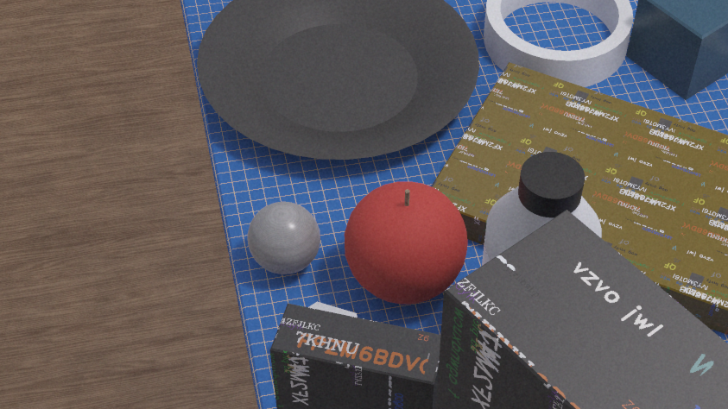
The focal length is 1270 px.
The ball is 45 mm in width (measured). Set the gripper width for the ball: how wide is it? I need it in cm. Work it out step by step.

True size = 4.5 cm (as stated)
Answer: 4.5 cm
